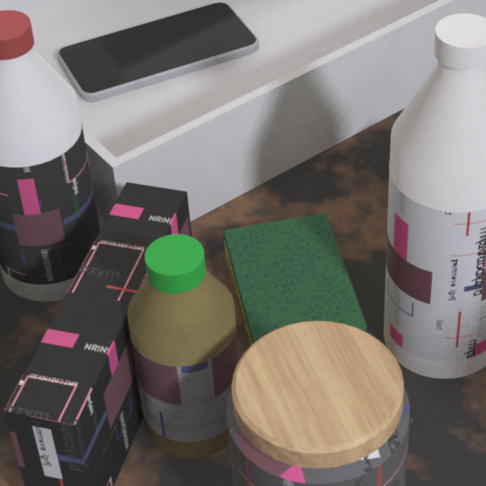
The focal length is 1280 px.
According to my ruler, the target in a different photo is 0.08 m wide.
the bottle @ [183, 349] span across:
0.05 m.
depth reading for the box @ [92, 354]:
0.66 m.
